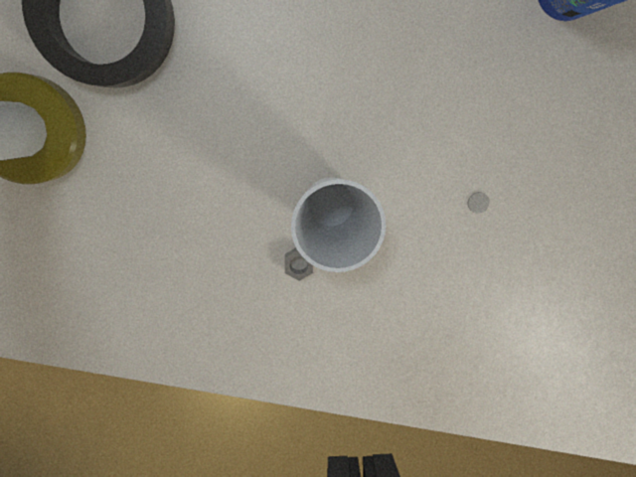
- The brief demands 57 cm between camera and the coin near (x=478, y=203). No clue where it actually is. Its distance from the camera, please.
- 43 cm.
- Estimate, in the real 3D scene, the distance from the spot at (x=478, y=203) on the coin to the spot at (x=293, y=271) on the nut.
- 17.9 cm.
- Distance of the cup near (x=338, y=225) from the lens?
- 42.8 cm.
